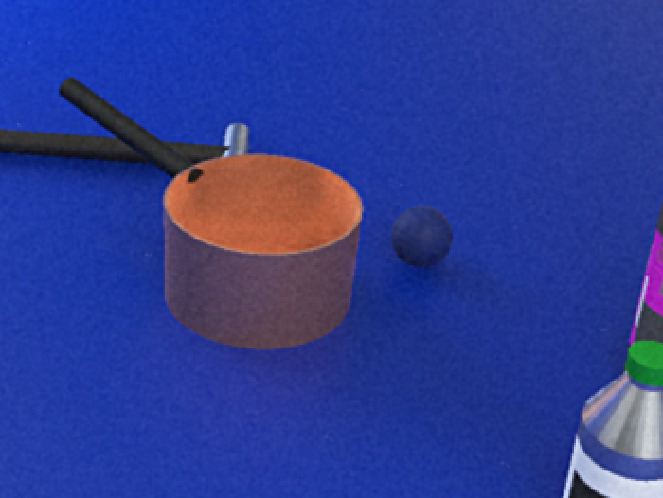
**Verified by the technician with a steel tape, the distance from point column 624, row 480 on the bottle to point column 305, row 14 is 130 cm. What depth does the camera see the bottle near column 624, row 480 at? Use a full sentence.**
The camera depth at the bottle near column 624, row 480 is 106.2 cm.

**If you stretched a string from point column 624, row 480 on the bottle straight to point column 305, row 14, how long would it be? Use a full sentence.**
Measured point to point, point column 624, row 480 on the bottle and point column 305, row 14 are 130 cm apart.

